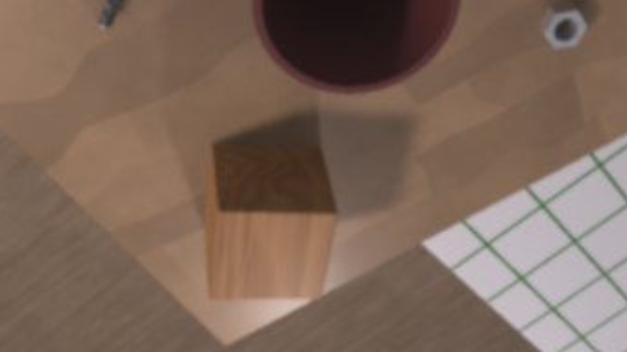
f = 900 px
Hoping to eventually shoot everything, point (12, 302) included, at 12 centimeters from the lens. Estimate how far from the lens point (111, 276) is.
The depth of point (111, 276) is 136.9 centimeters.
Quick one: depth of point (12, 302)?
The camera depth at point (12, 302) is 137.2 centimeters.
